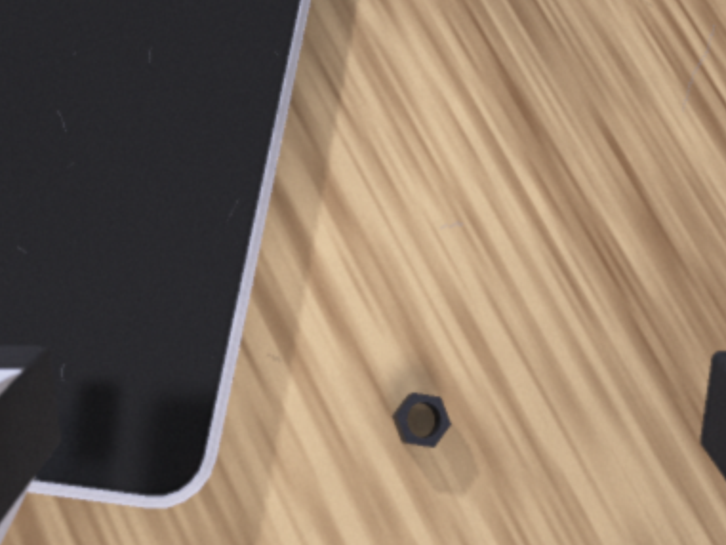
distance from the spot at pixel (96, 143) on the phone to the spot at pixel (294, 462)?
Straight line: 2.8 inches.

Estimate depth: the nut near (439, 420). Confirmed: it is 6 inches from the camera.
That's 6 inches.

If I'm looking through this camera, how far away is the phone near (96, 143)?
5.8 inches from the camera.

